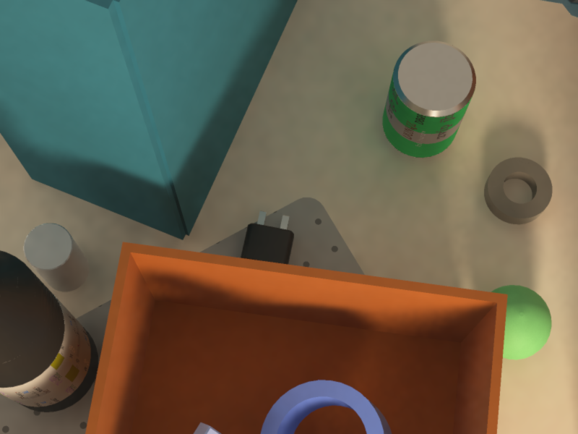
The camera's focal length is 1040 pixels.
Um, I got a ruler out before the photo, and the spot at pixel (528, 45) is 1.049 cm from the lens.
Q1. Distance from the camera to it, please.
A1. Roughly 1.049 m. The 1.049 cm figure must have the wrong number or unit.

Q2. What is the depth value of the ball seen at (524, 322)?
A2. about 0.896 m

